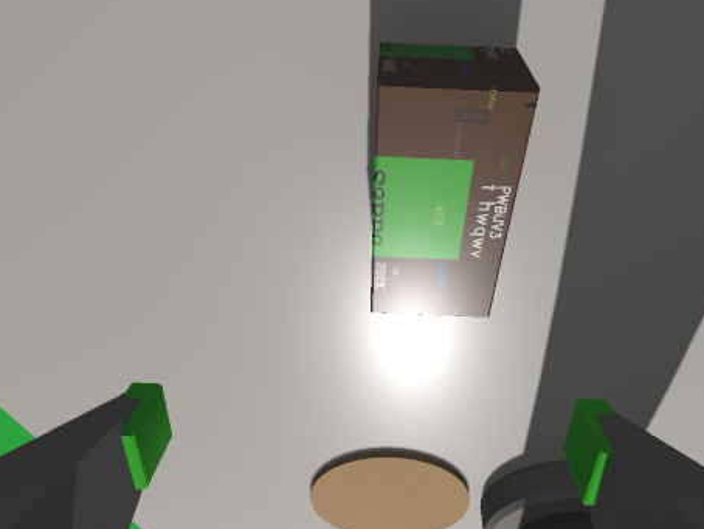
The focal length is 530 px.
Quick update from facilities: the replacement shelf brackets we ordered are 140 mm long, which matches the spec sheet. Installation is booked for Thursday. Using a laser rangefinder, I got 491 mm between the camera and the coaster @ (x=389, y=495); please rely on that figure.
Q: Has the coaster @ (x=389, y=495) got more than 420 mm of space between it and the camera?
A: Yes.
